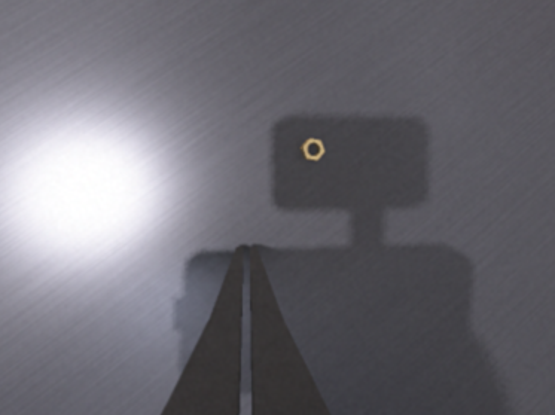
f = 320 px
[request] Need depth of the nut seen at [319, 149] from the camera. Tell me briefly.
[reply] The camera is 15.8 centimeters from the nut seen at [319, 149].
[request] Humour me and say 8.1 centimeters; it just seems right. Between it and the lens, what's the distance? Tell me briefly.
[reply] 15.8 centimeters.
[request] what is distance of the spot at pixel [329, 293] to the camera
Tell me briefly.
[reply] Approximately 17 centimeters.
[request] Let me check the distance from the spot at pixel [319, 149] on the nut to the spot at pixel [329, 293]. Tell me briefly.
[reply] About 7.4 centimeters, straight-line.
